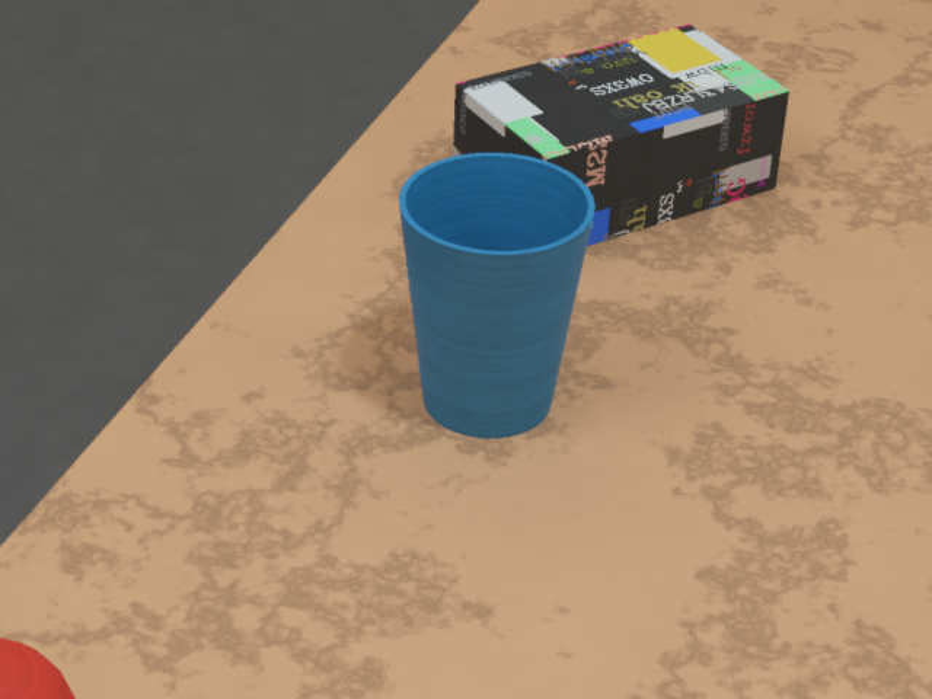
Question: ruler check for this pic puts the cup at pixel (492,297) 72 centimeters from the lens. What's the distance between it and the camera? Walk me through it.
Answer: Distance ≈ 72.0 cm (as stated)
So the depth is 72.0 cm.
